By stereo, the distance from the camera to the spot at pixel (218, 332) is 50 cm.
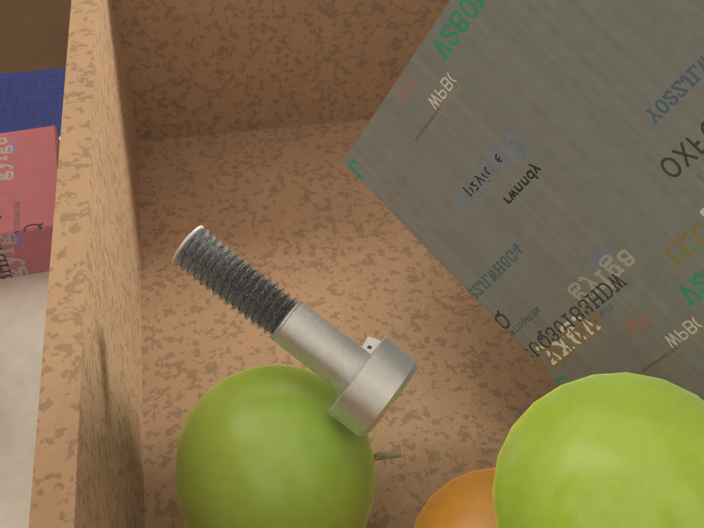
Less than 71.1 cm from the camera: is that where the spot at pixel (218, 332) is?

yes

